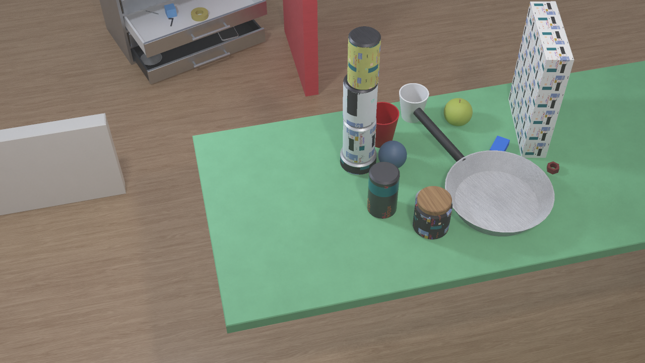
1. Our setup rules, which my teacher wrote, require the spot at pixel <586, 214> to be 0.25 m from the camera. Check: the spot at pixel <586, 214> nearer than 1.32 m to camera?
No
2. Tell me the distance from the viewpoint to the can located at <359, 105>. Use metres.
The can located at <359, 105> sits about 1.74 m away.
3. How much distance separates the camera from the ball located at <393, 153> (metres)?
Close to 1.86 m.
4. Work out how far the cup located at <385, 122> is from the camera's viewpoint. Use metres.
About 1.96 m from the camera.
